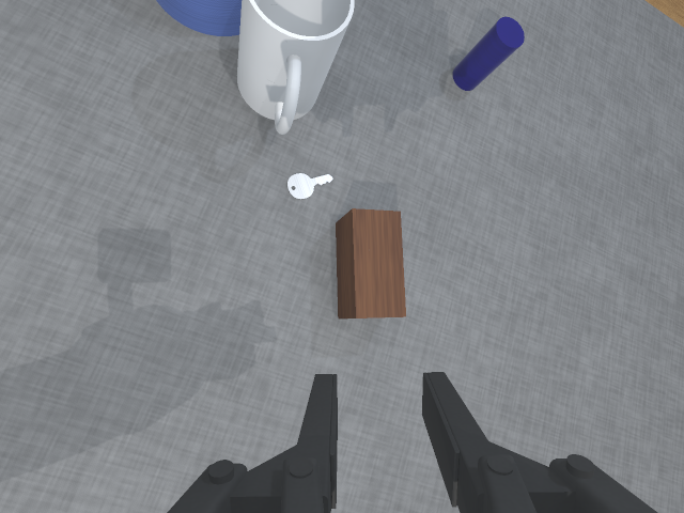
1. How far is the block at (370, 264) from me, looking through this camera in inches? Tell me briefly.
12.4 inches.
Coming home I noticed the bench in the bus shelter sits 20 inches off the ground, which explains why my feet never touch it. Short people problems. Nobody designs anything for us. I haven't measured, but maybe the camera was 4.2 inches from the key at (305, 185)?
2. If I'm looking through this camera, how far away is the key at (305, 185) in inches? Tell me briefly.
Maybe 14.1 inches.
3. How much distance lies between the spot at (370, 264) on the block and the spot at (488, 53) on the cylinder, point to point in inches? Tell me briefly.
Roughly 9.7 inches.
